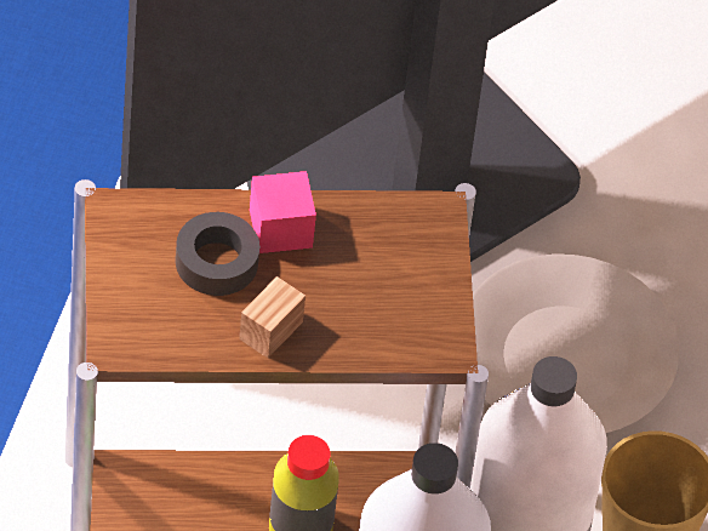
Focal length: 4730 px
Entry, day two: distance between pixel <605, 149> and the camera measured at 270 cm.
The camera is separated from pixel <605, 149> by 270 cm.
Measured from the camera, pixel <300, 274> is 233 cm away.
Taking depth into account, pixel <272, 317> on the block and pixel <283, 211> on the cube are 6 cm apart.
